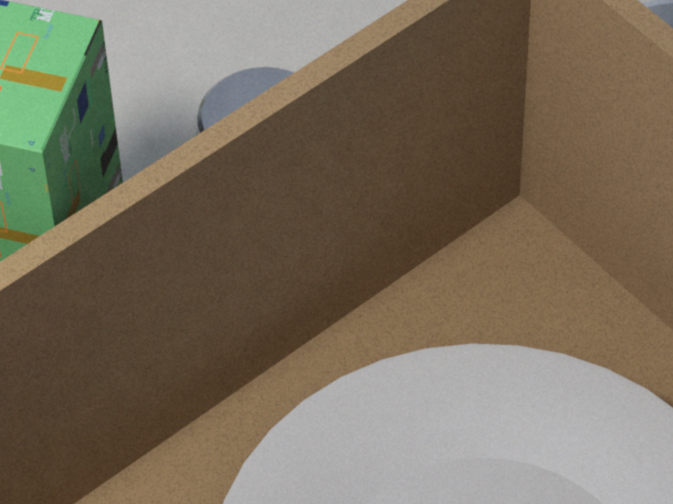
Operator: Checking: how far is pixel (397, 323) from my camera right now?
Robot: Approx. 1211 mm
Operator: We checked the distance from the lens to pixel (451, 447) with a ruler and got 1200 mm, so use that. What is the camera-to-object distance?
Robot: 1200 mm
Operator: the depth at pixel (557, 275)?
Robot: Approx. 1263 mm
